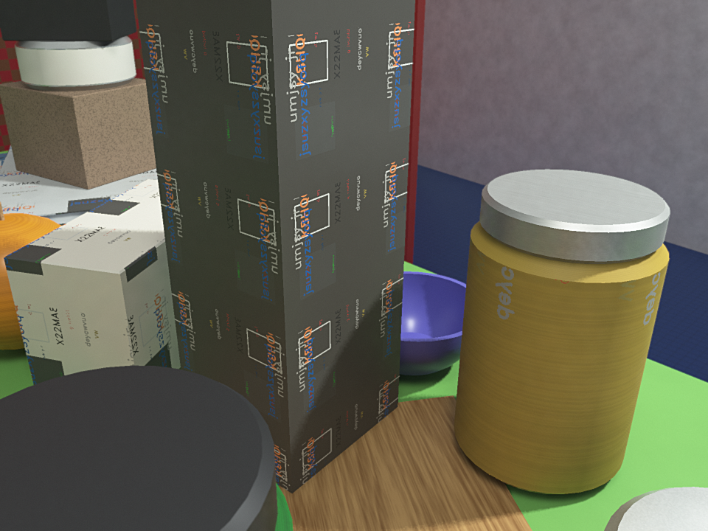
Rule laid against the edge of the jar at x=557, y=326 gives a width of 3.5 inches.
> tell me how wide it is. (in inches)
3.5 inches
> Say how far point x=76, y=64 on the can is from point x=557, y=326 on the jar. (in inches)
19.7 inches
